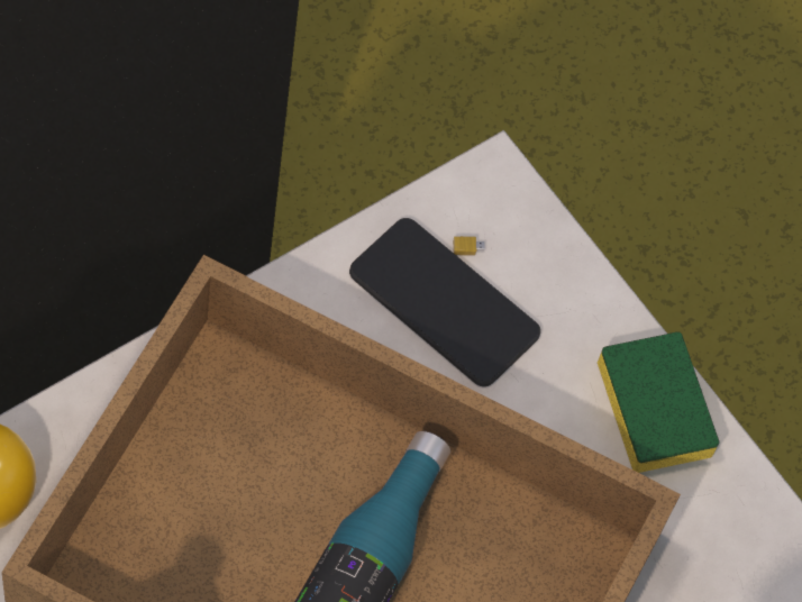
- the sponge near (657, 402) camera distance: 1.95 metres
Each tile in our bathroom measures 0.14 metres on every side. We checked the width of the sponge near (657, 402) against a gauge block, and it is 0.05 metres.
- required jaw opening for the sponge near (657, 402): 0.05 metres
